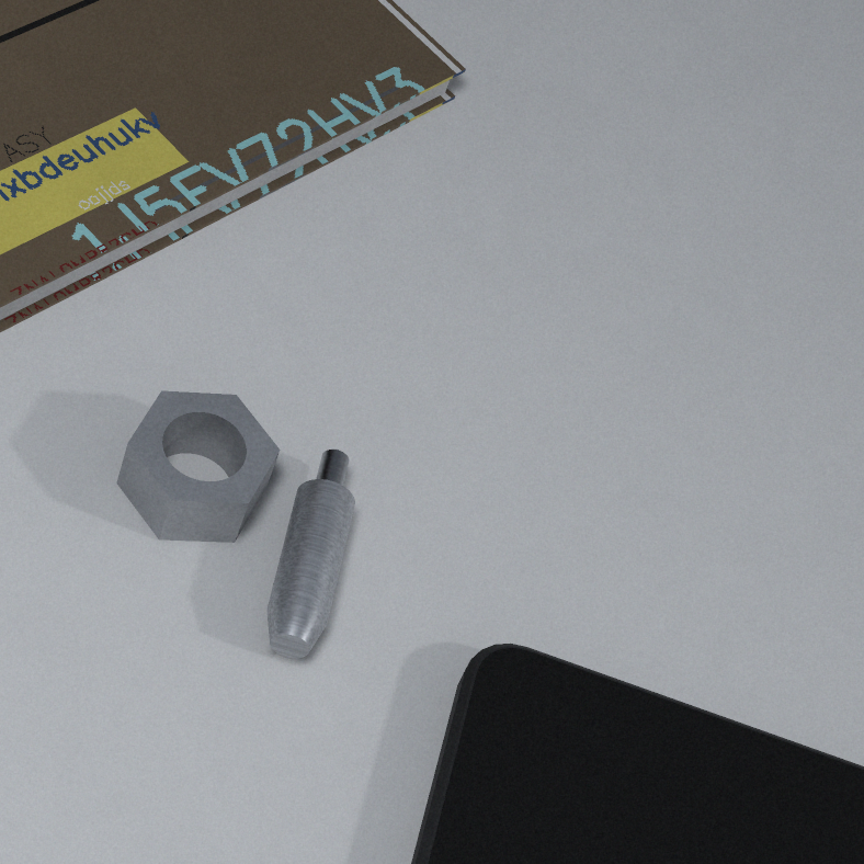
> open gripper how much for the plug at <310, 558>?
11 millimetres
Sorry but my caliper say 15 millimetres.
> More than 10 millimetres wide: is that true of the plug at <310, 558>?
yes
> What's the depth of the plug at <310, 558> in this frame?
584 millimetres
